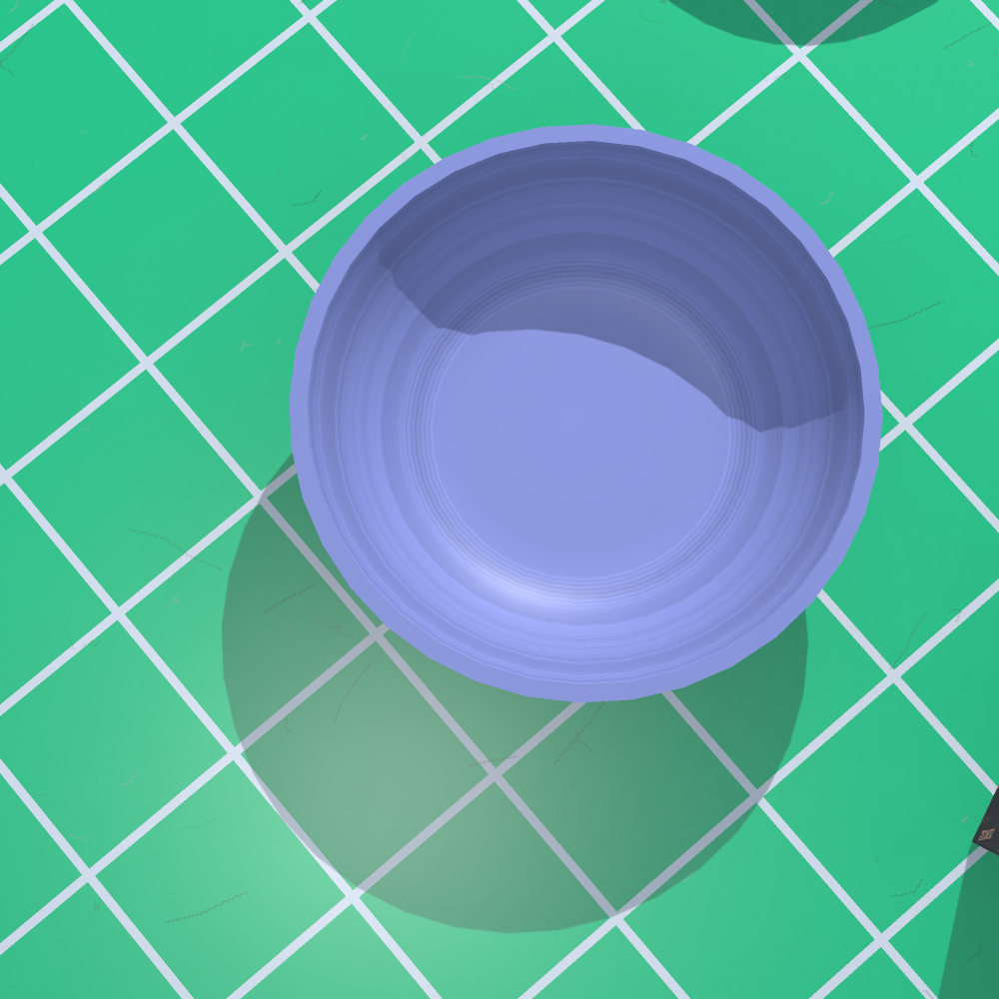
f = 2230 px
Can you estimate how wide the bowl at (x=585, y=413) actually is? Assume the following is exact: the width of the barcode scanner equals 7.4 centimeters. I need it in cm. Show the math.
Depth ≈ 37.5 cm
Opposite edges: (322, 281), (849, 545)
Size in pixels = √((849 − 322)² + (545 − 281)²) = 589 px
Actual size = depth × size in pixels / focal length = 37.5 × 589 / 2230 = 9.9 cm
